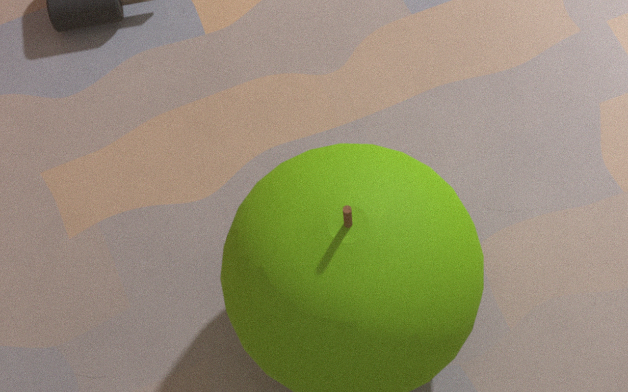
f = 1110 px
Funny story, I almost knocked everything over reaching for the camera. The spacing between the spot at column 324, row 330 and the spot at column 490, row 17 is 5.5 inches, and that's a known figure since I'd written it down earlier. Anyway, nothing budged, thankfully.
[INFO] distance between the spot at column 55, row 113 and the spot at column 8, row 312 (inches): 2.6
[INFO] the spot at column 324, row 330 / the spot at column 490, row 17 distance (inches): 5.5
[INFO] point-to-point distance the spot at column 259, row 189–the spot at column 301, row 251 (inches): 1
